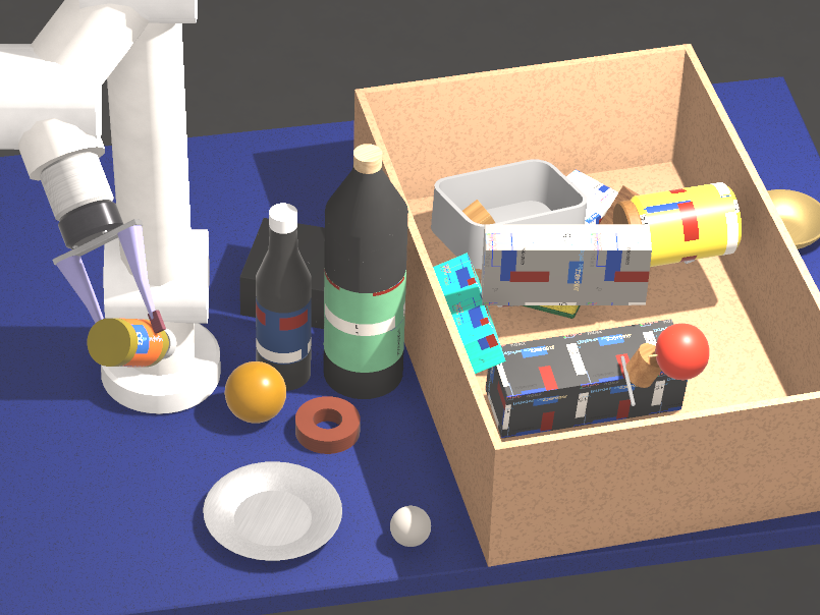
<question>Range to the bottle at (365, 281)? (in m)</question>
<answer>3.41</answer>
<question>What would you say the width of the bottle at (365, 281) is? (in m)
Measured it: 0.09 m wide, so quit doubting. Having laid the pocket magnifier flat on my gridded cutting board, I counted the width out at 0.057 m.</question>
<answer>0.09</answer>
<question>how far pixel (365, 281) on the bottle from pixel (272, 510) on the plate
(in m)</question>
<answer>0.27</answer>
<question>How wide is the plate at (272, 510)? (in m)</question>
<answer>0.15</answer>
